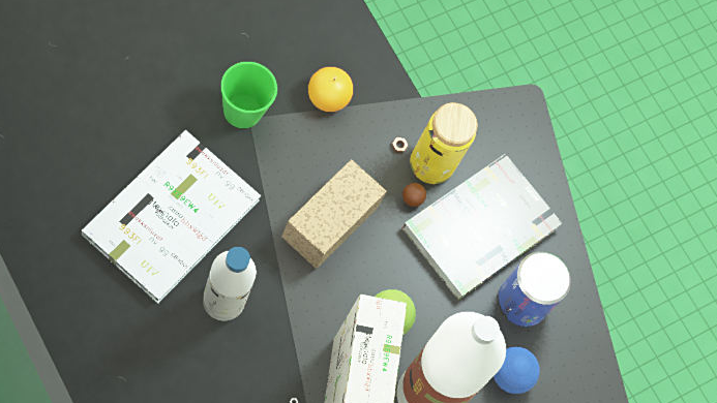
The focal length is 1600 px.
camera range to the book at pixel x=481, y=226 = 224 centimetres.
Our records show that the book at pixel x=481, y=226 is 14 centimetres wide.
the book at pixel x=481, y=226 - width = 14 centimetres.
